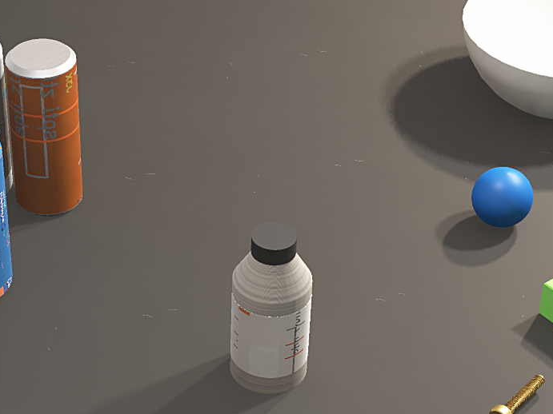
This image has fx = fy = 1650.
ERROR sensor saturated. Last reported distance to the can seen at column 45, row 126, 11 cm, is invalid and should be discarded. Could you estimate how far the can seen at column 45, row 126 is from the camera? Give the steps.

Actual span ≈ 13.9 cm
Opposite edges: (39, 39), (52, 215)
Apparent span = √((52 - 39)² + (215 - 39)²) = 176 px
Distance = focal length × actual span / apparent span = 1650 × 13.9 / 176 = 130.3 cm
